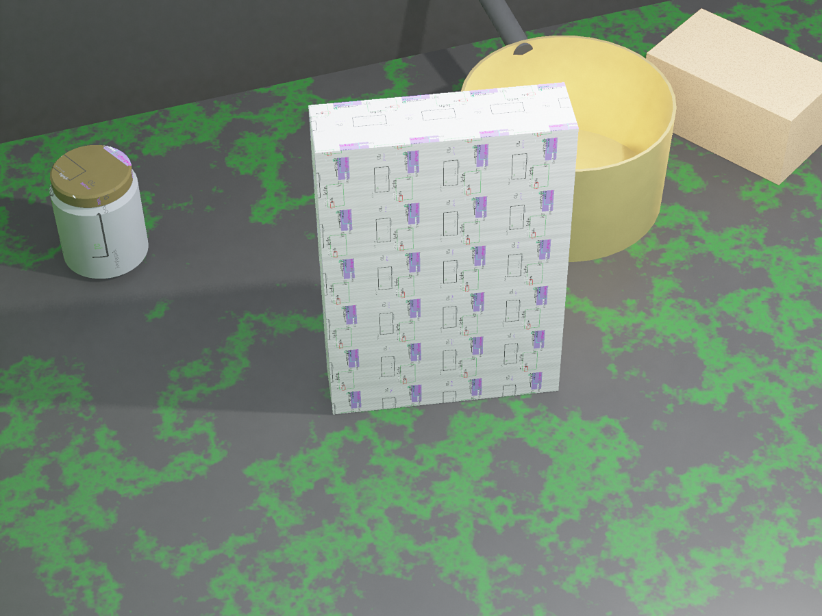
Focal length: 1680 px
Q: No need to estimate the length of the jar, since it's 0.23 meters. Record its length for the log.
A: 0.23 meters.
